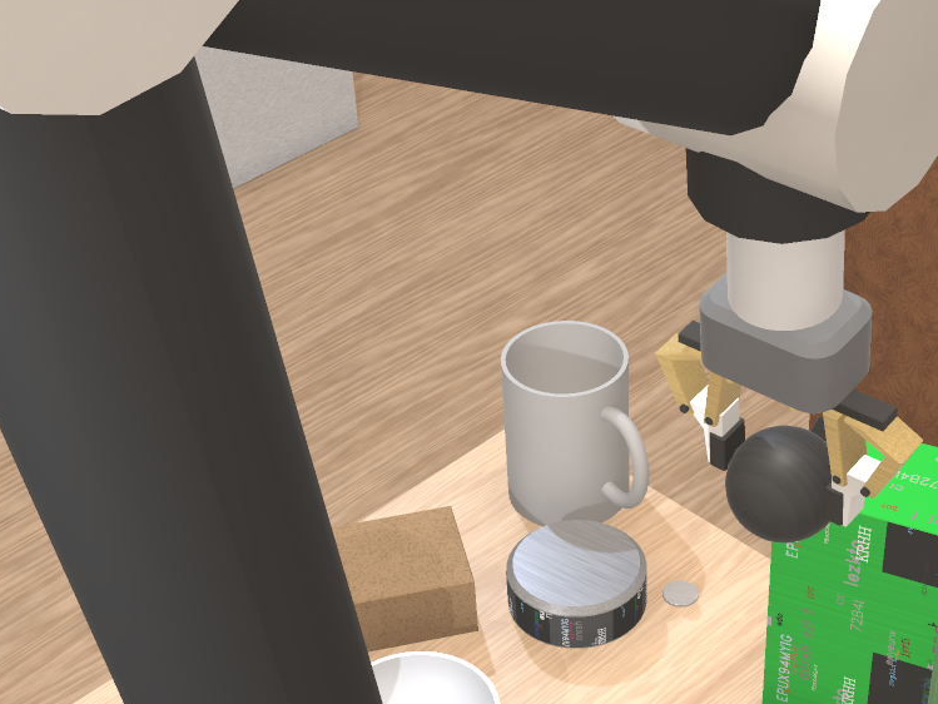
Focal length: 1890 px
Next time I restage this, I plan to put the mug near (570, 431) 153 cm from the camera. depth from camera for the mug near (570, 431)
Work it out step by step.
Actual span ≈ 12.6 cm
Opposite edges: (568, 321), (581, 519)
Span in pixels = √((581 − 568)² + (519 − 321)²) = 198 px
Distance from the camera = focal length × actual span ÷ span in pixels = 1890 × 12.6 ÷ 198 = 120.3 cm
